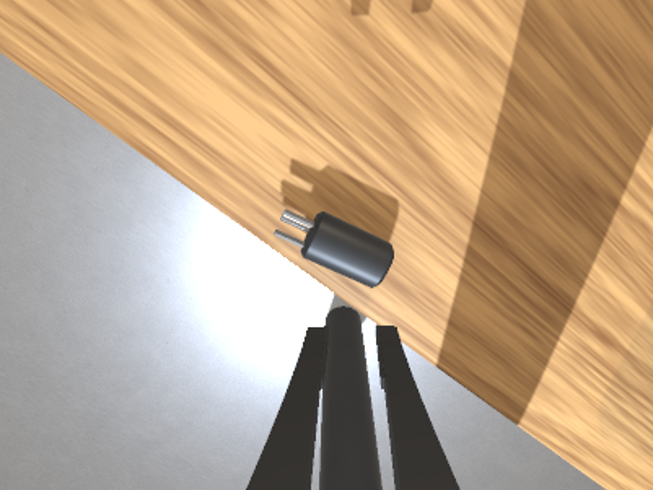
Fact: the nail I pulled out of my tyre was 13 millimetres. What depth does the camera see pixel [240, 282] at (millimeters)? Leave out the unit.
991
